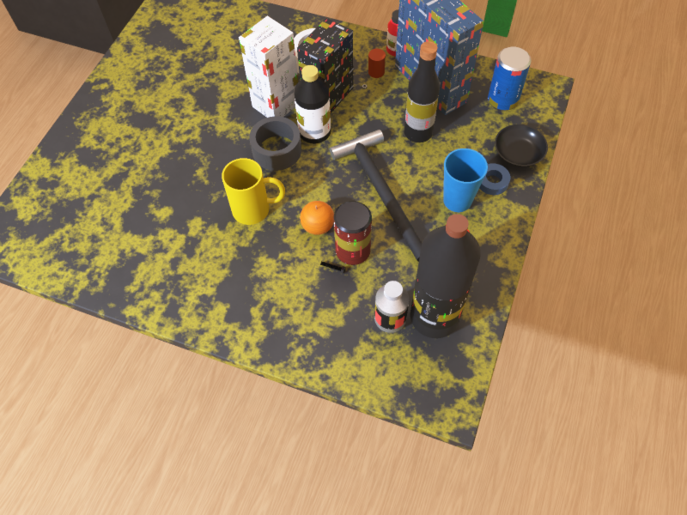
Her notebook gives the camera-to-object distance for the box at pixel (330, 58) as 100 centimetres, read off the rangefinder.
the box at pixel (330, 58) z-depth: 100 centimetres.
